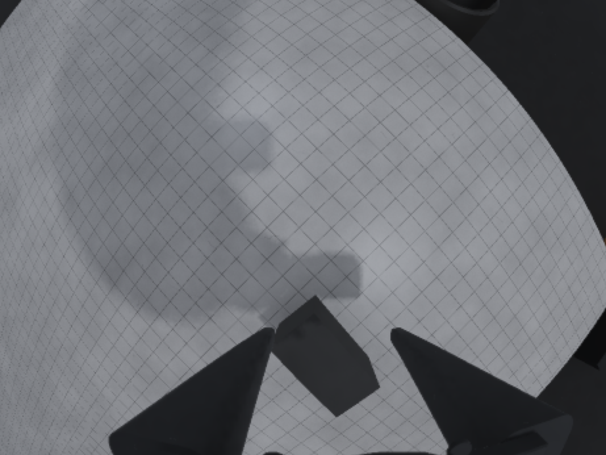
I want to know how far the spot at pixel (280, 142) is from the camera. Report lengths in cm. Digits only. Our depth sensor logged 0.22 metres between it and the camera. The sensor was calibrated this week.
22
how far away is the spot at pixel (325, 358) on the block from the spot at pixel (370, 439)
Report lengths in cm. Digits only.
12.7
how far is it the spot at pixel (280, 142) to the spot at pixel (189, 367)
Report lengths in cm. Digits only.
19.7
